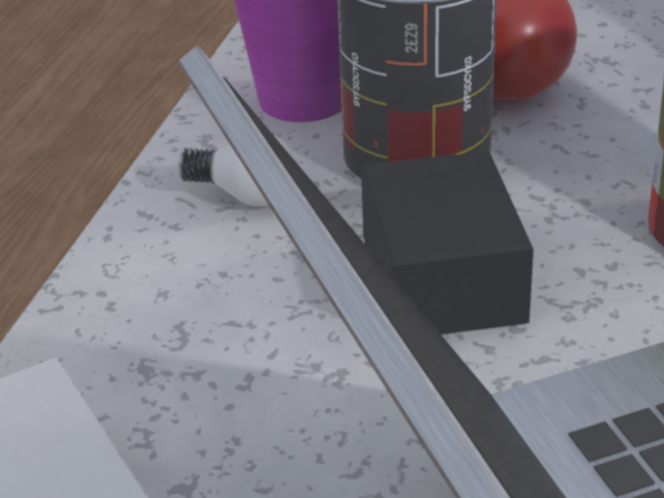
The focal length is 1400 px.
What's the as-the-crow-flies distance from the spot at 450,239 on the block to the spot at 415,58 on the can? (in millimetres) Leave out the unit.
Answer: 98
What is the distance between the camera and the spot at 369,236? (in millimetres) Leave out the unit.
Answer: 625
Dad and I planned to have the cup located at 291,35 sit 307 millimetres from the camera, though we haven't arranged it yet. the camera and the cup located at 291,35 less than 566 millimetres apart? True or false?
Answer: false
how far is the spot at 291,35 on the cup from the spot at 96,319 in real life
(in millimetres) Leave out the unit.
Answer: 184
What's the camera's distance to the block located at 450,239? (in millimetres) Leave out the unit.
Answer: 578
